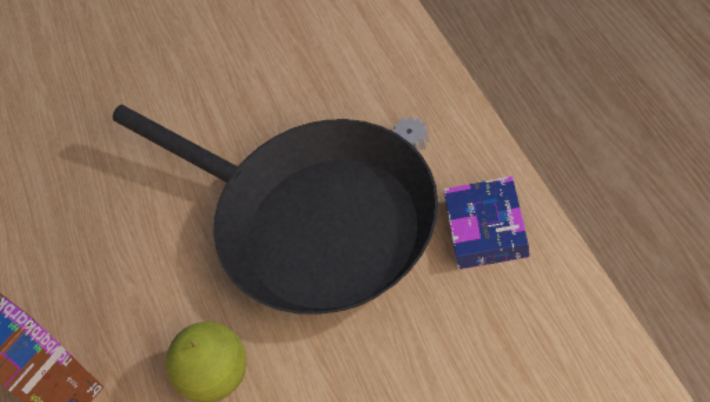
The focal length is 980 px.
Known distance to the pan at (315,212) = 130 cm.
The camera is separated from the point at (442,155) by 131.7 cm.
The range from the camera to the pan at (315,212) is 130 cm.
